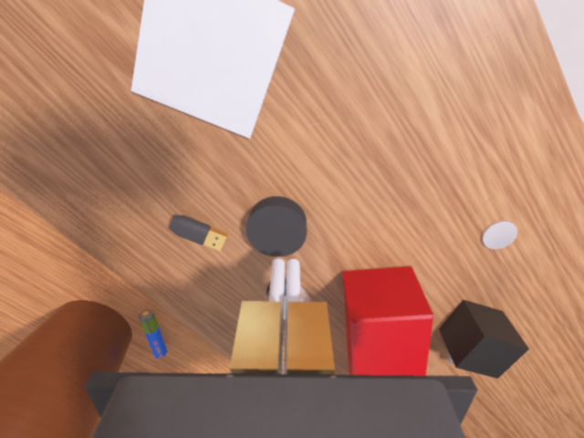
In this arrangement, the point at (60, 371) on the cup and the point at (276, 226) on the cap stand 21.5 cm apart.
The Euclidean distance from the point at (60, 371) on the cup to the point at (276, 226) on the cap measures 21.5 cm.
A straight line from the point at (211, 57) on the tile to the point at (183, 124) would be 5.5 cm long.
